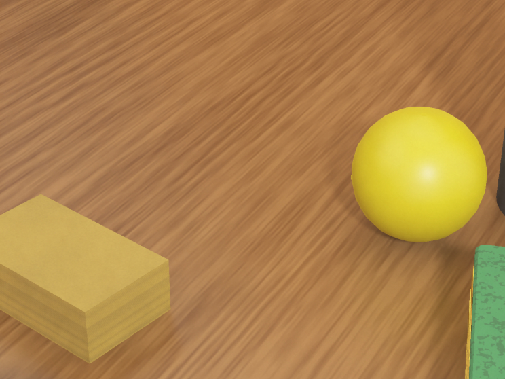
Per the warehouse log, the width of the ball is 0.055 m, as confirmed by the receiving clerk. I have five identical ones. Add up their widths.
Going by the figure you gave, it's 0.275 m.
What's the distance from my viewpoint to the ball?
The camera sees the ball at a depth of 0.46 m.
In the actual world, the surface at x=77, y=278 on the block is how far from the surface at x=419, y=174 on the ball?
The vector from the surface at x=77, y=278 on the block to the surface at x=419, y=174 on the ball has a length of 0.137 m.
